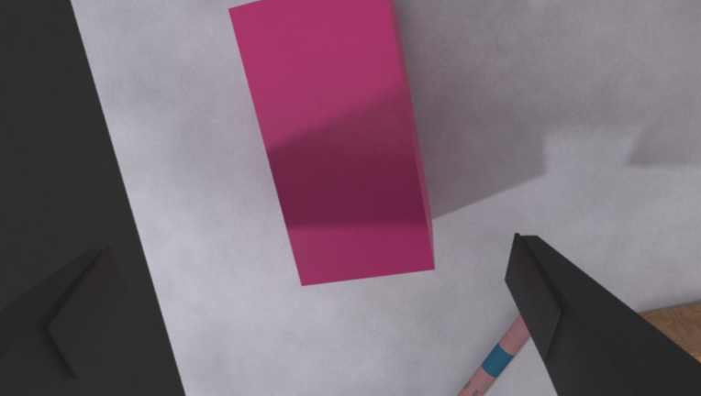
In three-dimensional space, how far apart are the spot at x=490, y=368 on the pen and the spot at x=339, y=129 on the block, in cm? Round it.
12 centimetres
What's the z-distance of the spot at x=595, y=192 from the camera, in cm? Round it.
15 centimetres
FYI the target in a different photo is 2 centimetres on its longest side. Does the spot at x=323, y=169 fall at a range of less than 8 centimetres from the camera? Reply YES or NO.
NO
